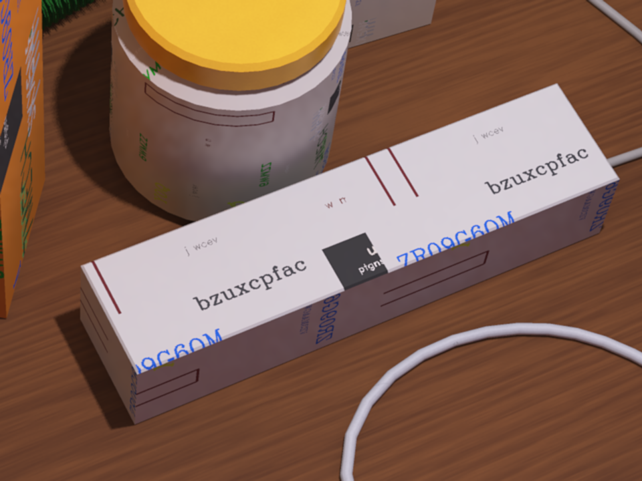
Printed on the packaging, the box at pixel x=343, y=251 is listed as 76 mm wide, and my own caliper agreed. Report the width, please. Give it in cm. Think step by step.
Real span = 7.6 cm, as given
So the width is 7.6 cm.
